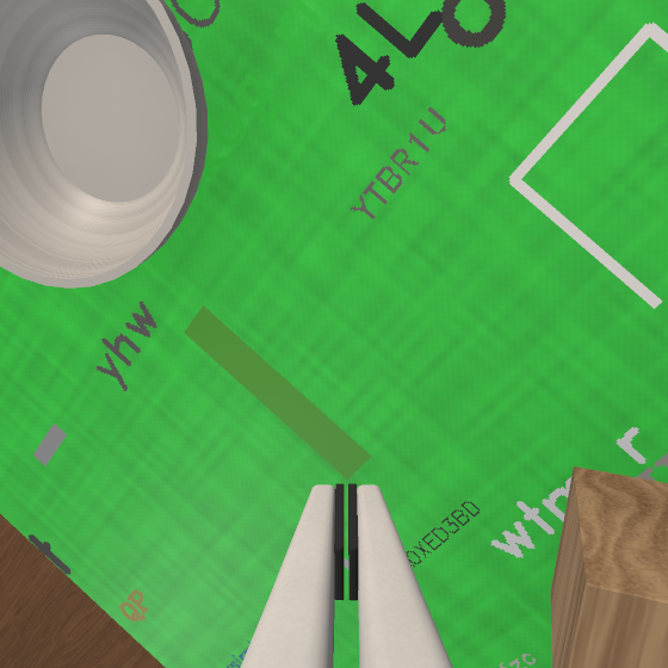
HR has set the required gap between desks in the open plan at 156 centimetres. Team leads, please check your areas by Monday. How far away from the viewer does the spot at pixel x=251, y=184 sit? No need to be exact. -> Looks like 22 centimetres.
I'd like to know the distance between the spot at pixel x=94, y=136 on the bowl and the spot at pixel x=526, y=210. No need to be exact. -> Somewhere around 15 centimetres.
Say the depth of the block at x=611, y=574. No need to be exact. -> Approximately 16 centimetres.
